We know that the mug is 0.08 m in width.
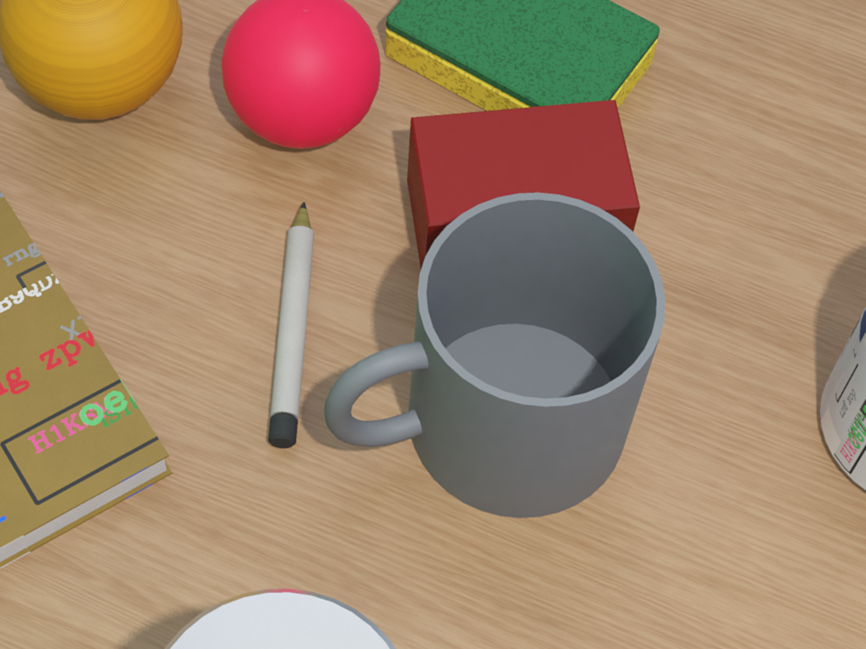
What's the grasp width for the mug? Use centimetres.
8 centimetres, going by the figure you gave.
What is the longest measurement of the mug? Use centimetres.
It's 11.3 centimetres long.
